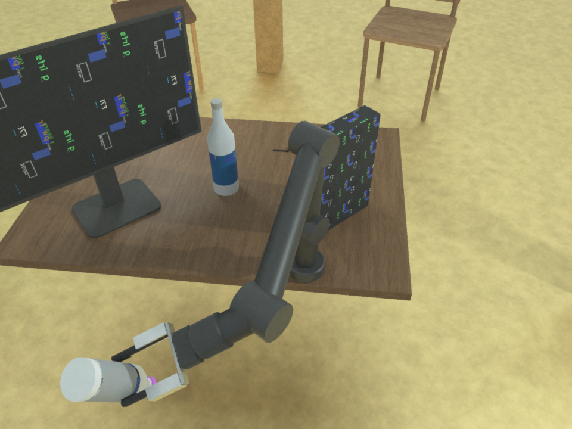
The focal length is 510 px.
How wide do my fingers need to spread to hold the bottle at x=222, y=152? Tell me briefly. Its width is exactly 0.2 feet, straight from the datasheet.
The width across the bottle at x=222, y=152 works out to 0.2 feet.
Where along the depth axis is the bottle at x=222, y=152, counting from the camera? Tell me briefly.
The bottle at x=222, y=152 has a depth from the camera of 4 feet.
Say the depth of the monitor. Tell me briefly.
The monitor sits 3.6 feet from the camera.
